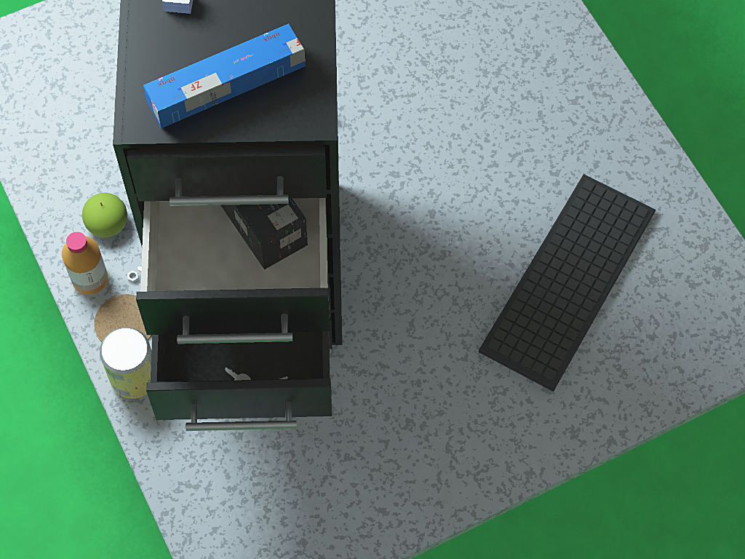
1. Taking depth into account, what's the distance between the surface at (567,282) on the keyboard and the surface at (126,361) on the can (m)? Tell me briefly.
That's roughly 0.69 metres.
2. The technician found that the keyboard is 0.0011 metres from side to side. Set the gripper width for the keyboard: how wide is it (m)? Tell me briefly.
Roughly 0.13 metres. The 0.0011 metres figure must have the wrong number or unit.
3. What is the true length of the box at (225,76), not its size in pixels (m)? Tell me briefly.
That's around 0.19 metres.
